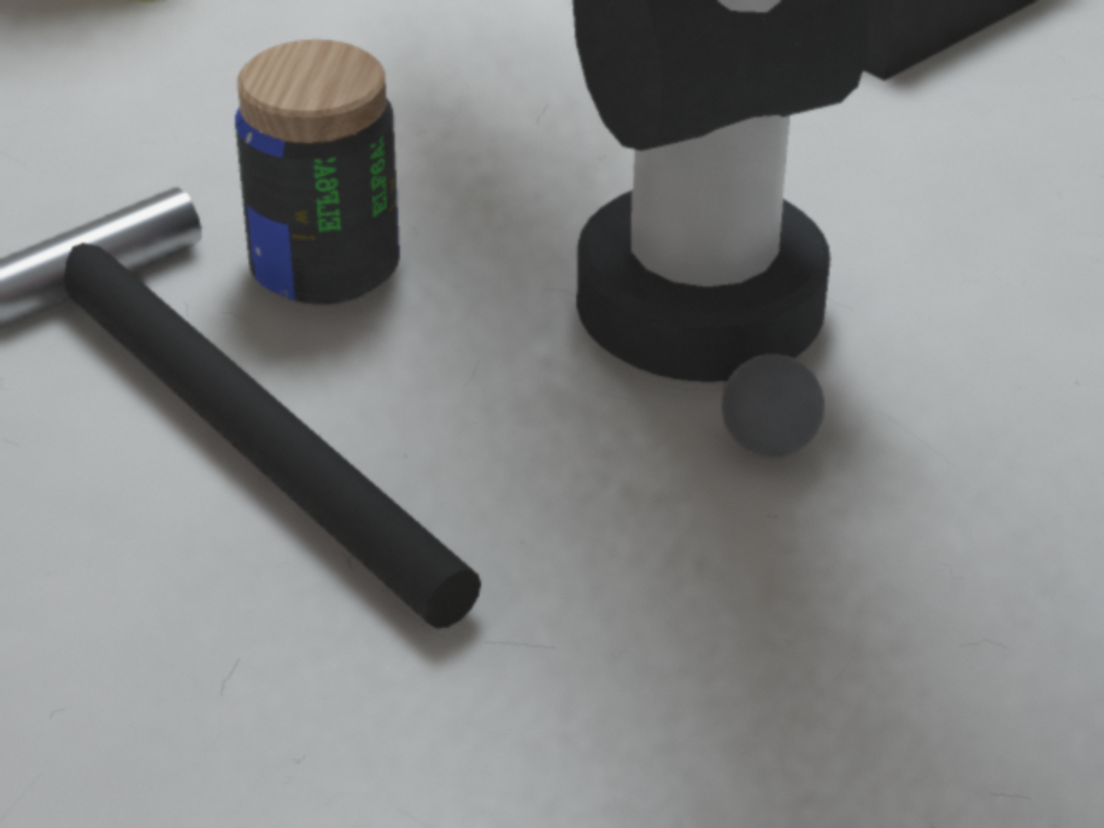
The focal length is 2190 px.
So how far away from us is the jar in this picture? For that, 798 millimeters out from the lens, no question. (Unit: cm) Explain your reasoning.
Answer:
Distance ≈ 79.8 cm, as given
Answer: 79.8 cm
